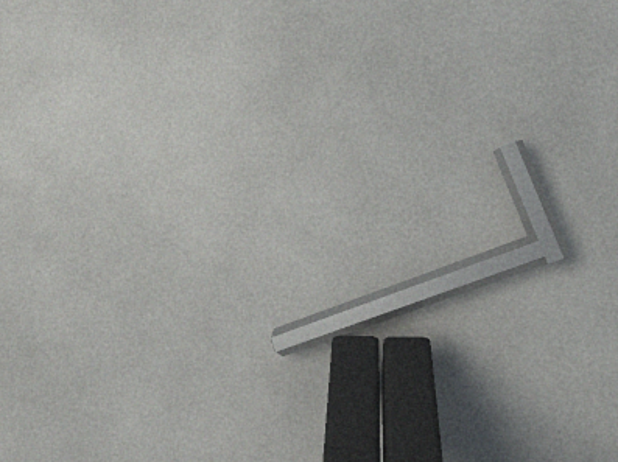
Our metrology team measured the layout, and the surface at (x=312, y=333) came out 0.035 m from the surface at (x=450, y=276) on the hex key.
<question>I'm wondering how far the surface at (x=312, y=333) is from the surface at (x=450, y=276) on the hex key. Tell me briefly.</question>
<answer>0.035 m</answer>
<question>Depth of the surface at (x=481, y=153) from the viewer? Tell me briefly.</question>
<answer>0.134 m from the camera.</answer>
